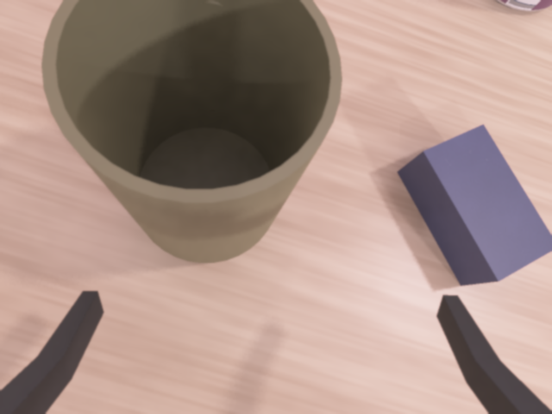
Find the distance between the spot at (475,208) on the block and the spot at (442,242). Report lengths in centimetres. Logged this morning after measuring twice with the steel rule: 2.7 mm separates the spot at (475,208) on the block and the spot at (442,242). 2.7 mm can't be right. It looks like about 2.7cm.
